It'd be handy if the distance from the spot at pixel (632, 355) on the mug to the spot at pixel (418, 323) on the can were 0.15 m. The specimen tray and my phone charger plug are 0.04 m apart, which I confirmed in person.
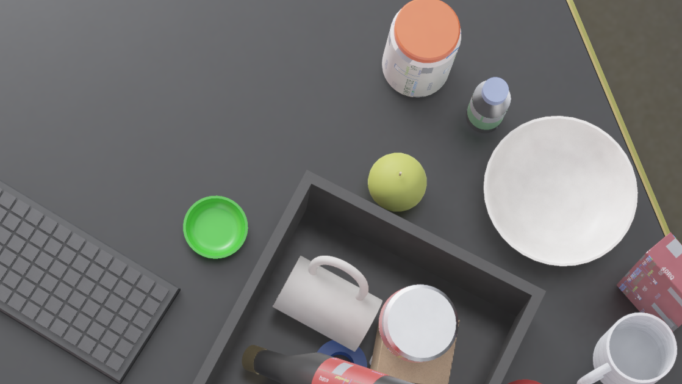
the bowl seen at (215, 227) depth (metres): 2.38
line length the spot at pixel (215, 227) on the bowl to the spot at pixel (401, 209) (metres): 0.22
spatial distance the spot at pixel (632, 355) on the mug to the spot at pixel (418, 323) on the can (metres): 0.29
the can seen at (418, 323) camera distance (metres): 2.24
